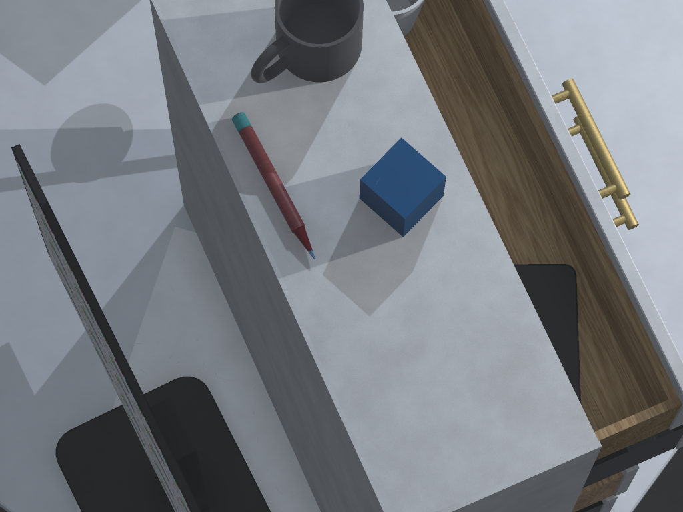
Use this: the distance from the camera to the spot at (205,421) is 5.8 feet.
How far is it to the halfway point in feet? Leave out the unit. 2.9
